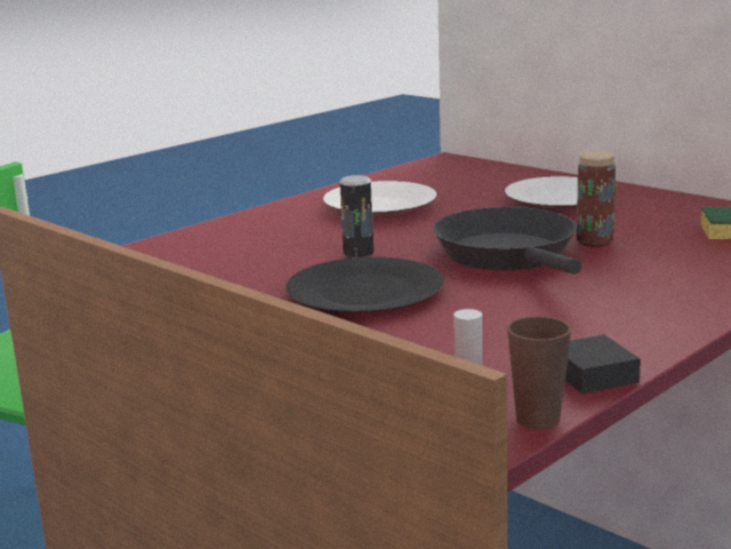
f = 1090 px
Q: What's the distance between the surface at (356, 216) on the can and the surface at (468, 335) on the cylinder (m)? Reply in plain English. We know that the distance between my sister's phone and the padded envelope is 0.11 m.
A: They're about 0.49 m apart.
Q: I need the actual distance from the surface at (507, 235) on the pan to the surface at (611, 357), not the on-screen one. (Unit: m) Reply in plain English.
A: Around 0.61 m.
